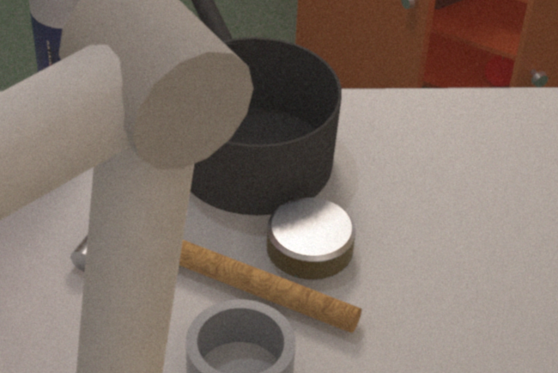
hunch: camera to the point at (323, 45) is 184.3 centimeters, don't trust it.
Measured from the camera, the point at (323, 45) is 256.9 centimeters away.
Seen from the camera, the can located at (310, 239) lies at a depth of 120.7 centimeters.
